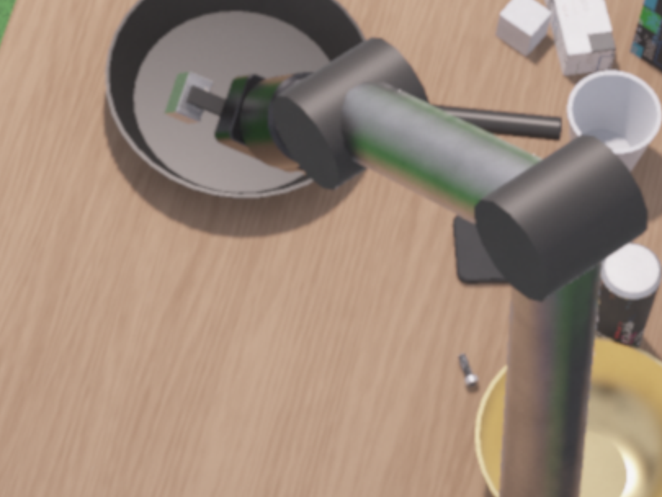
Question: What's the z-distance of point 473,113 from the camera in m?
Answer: ~3.52 meters

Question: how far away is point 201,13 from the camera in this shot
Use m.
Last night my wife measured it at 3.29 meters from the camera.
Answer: 3.29 meters

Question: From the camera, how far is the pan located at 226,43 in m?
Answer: ~3.28 meters

